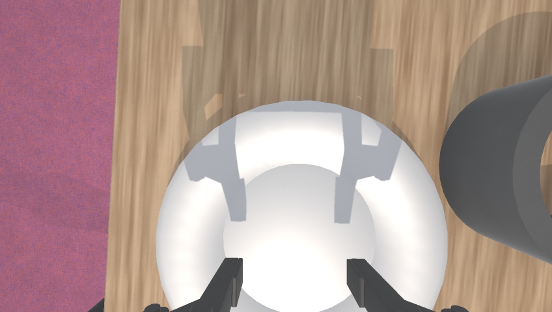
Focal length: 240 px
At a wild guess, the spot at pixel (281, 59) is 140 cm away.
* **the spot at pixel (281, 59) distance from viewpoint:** 15.2 cm
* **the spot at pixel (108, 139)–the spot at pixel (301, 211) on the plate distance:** 114.1 cm
